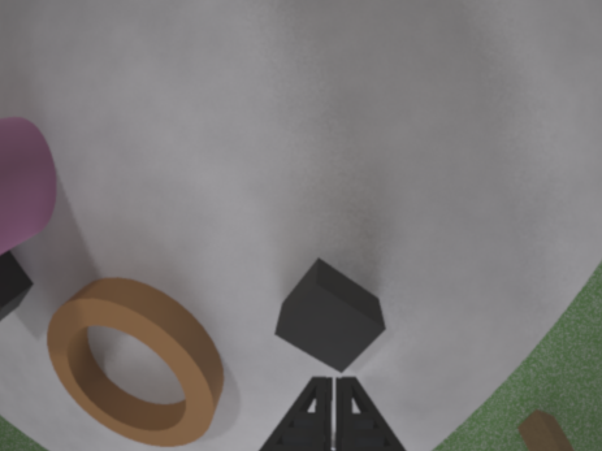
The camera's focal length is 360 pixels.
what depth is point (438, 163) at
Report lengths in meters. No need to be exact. roughly 0.15m
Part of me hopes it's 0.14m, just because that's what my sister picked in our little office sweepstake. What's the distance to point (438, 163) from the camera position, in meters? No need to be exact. roughly 0.15m
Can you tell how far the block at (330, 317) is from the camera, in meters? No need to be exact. roughly 0.14m
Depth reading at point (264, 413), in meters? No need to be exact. roughly 0.2m
